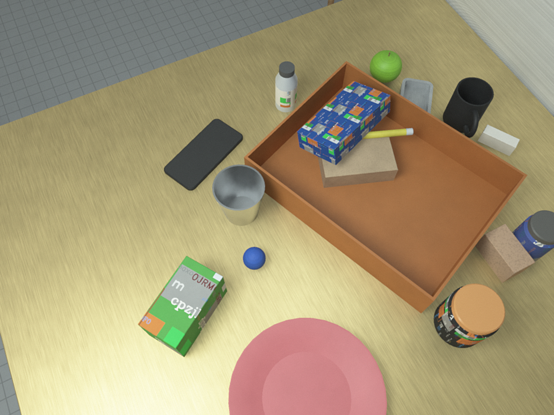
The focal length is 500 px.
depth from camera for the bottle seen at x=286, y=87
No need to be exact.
0.95 m
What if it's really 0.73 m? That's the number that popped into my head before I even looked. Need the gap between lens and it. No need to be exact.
0.95 m
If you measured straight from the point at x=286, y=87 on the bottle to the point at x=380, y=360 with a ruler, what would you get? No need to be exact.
0.52 m
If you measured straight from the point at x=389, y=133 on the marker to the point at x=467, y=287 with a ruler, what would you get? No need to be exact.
0.33 m
